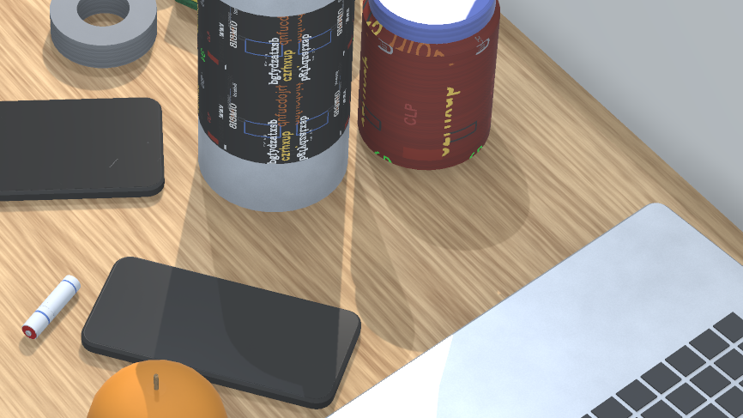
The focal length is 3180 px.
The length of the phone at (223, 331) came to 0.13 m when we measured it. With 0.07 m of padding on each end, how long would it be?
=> That comes to 0.27 m.
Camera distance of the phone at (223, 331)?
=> 1.57 m from the camera.
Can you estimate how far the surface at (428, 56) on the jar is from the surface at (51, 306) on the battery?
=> I get 0.23 m.
